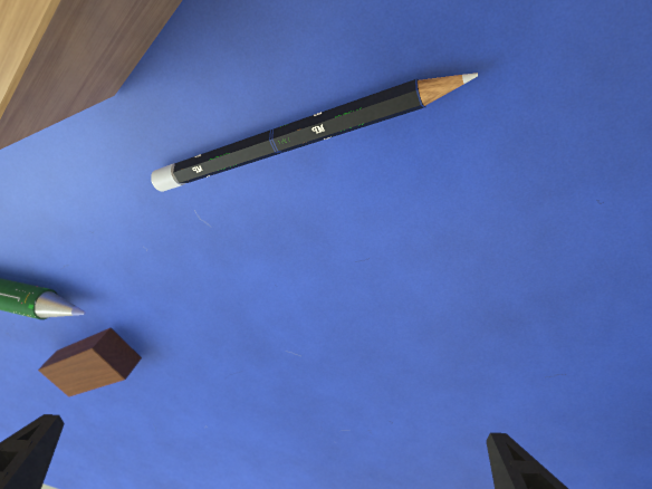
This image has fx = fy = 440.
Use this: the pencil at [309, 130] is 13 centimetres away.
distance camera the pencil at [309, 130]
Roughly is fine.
13 centimetres.
